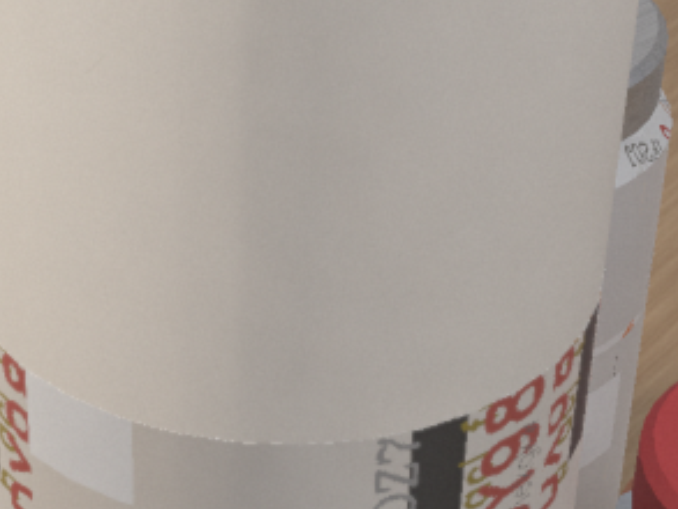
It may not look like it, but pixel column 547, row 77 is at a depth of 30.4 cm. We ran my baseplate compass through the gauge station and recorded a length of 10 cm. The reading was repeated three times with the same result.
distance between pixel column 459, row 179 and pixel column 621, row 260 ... 19.8 cm.
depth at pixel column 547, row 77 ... 30.4 cm.
